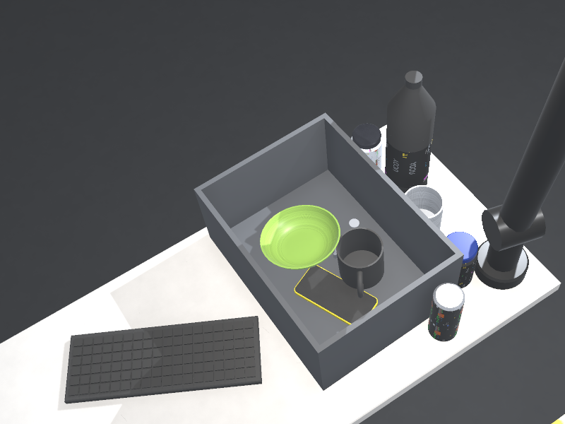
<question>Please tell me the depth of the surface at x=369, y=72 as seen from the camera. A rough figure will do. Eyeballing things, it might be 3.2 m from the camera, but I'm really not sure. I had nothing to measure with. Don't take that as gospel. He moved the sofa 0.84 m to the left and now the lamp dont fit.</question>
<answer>The z-distance from the camera to the surface at x=369, y=72 is 2.9 m.</answer>
